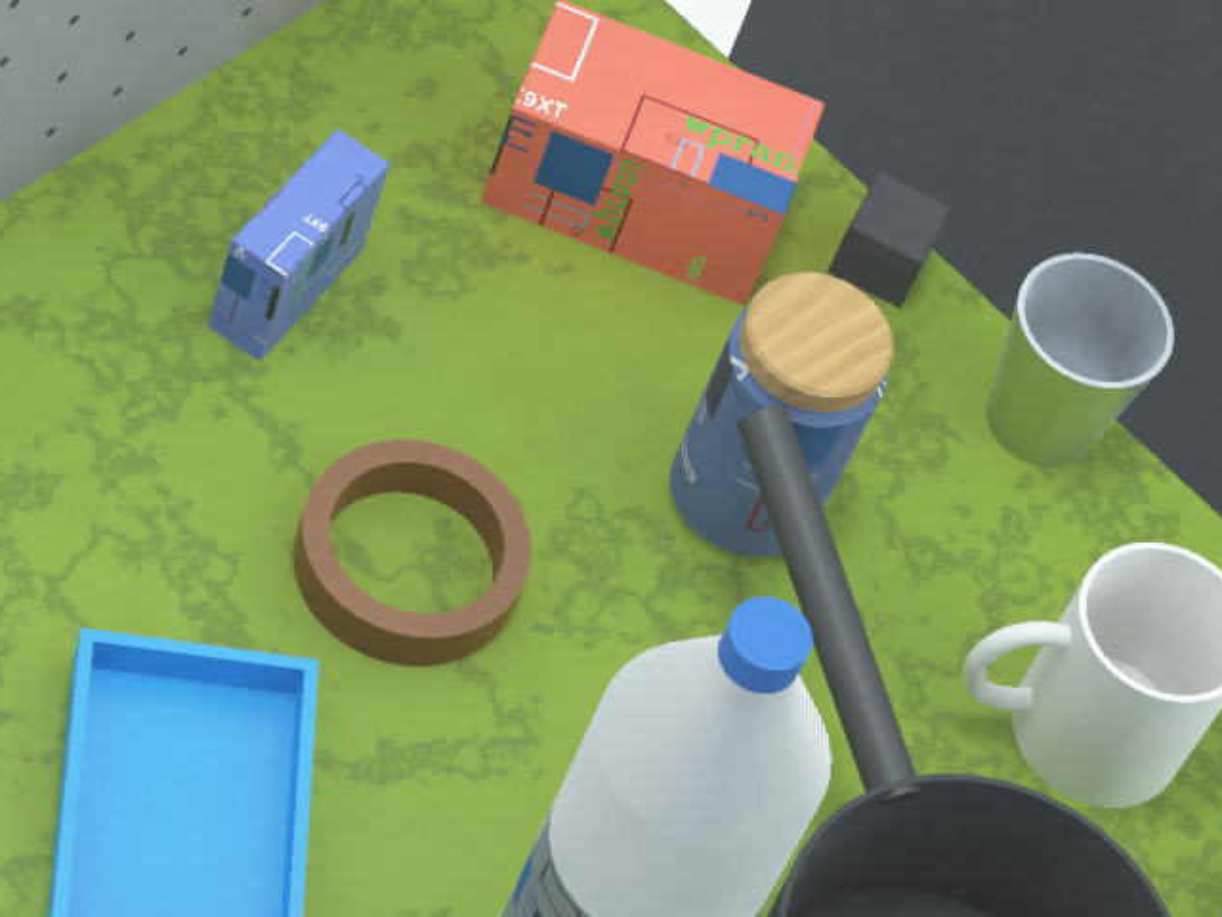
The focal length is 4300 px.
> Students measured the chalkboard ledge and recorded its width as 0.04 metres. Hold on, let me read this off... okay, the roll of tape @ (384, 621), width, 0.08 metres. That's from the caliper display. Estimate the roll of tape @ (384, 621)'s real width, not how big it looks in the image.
0.08 metres.
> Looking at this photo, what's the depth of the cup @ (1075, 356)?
1.61 metres.
